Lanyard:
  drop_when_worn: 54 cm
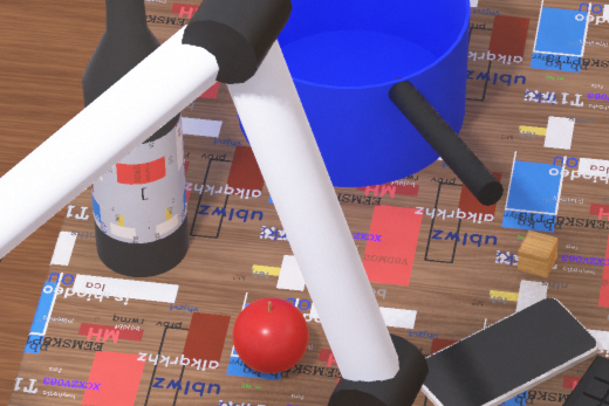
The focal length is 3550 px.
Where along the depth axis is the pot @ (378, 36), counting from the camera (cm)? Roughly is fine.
308
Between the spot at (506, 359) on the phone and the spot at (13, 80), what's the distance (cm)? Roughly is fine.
150
